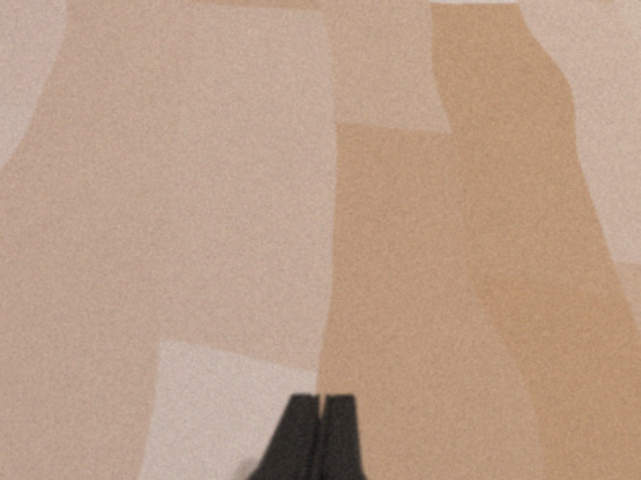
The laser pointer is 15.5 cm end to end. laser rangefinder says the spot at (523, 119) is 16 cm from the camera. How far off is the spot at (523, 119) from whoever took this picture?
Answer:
16 cm.
